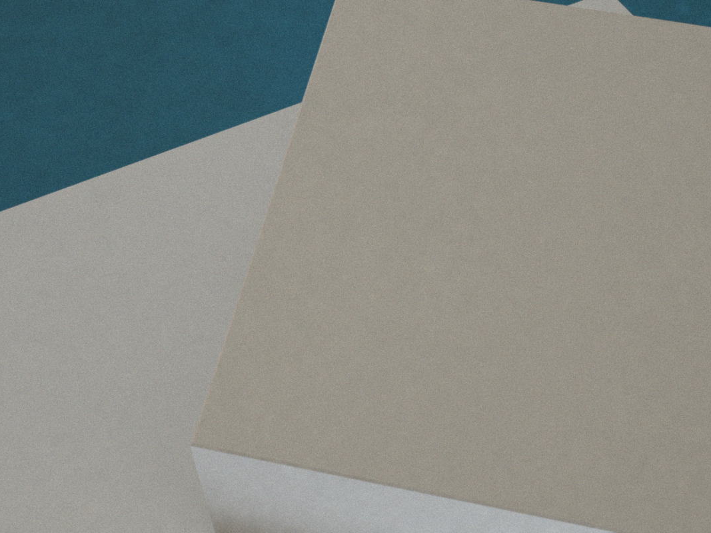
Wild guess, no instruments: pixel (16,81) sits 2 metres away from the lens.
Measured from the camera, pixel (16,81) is 2.41 metres away.
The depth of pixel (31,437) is 0.37 metres.
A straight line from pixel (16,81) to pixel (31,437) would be 2.24 metres long.
